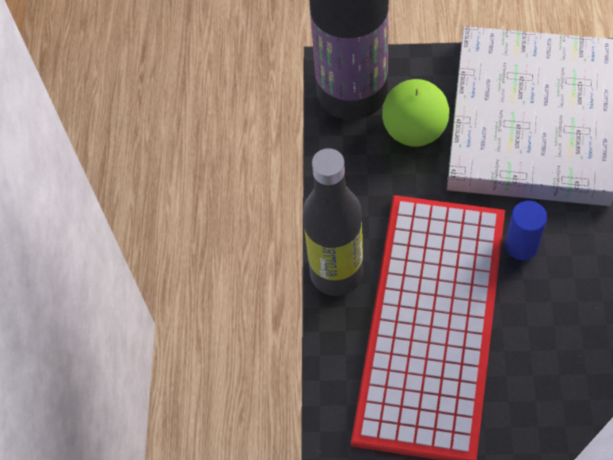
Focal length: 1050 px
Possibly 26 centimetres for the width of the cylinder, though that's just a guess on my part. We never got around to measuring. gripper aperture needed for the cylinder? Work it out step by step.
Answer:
Depth ≈ 114.8 cm
Edges: (509, 226), (541, 234)
Apparent span = √((541 − 509)² + (234 − 226)²) = 33 px
Actual span = depth × apparent span / focal length = 114.8 × 33 / 1050 = 3.6 cm
